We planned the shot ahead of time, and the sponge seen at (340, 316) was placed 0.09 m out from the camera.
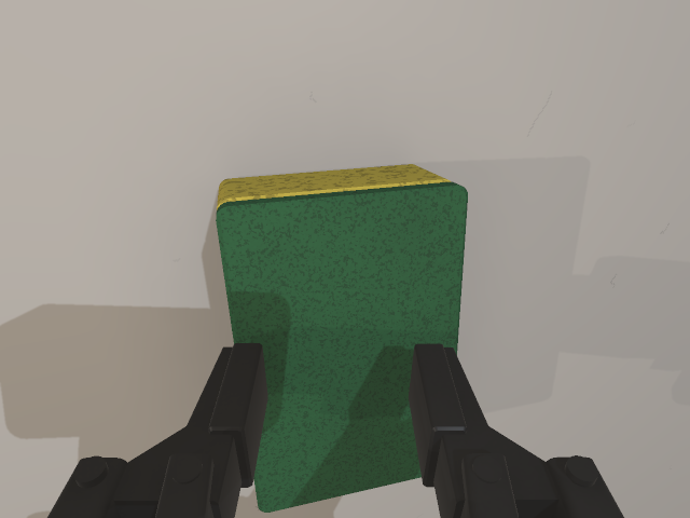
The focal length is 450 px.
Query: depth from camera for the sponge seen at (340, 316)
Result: 0.09 m.
